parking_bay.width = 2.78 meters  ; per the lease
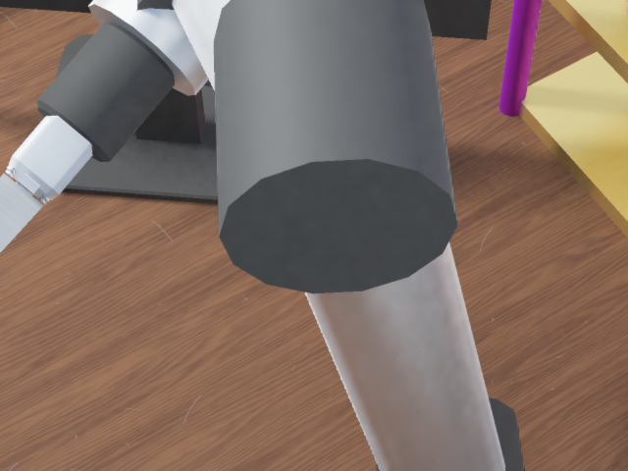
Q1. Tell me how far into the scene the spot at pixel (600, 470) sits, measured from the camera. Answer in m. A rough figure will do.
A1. About 1.09 meters.

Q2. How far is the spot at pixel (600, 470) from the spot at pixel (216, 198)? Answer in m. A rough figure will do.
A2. Roughly 0.38 meters in a straight line.

